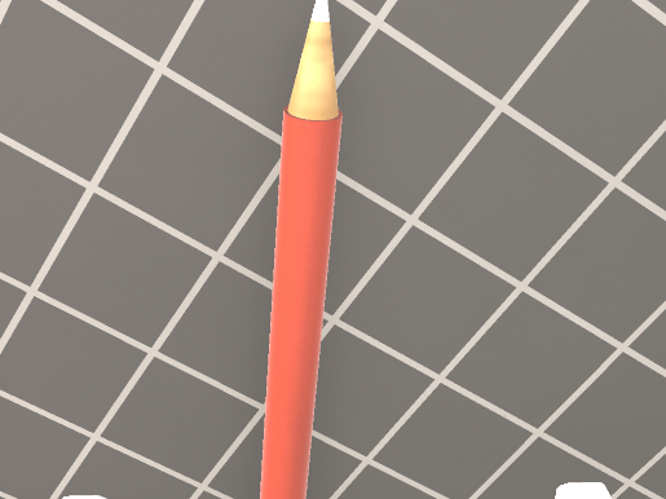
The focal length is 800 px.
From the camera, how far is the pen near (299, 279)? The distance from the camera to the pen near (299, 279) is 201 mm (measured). 201 mm.
